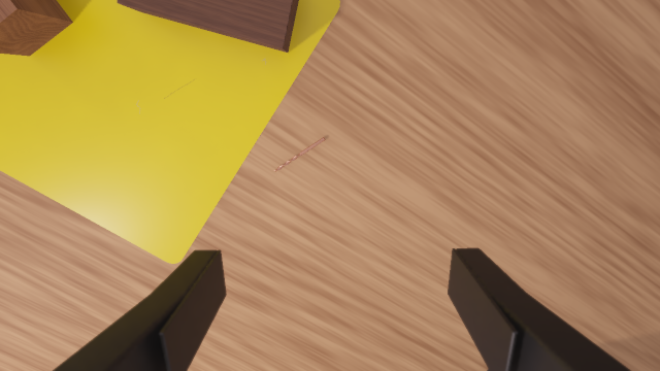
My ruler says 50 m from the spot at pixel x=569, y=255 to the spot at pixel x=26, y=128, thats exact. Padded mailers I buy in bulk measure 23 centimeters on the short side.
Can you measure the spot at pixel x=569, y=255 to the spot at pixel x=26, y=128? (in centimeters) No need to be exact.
That 50 m doesn't fit this picture. I'd estimate 50 centimeters.
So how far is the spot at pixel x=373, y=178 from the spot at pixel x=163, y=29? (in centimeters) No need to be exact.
It's about 21 centimeters.
